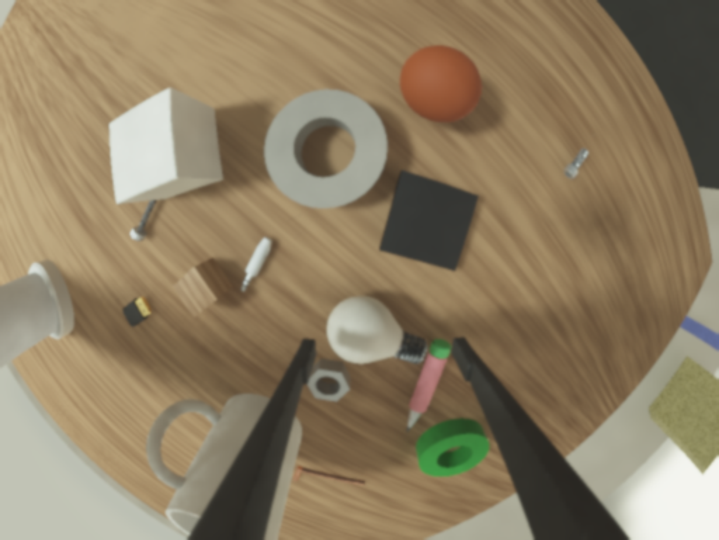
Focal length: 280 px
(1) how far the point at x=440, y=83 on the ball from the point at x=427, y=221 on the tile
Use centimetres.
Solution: roughly 7.4 cm
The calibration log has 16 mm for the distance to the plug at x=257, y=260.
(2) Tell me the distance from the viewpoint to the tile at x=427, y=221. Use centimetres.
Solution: roughly 15.2 cm
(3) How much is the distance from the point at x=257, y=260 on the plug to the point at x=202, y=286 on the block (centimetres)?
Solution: roughly 3.7 cm
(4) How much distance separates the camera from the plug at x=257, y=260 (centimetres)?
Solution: About 16 cm, going by the photo. Is 16 mm a typo?
